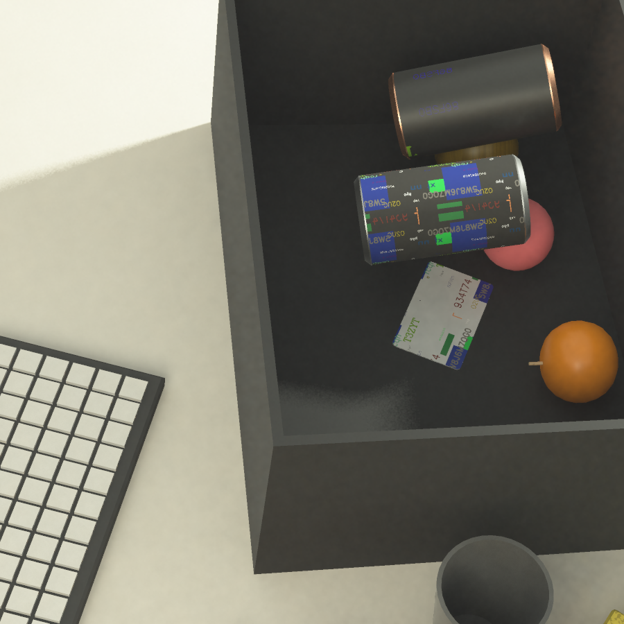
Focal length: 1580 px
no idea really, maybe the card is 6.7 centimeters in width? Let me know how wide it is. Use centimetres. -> About 5.4 centimeters
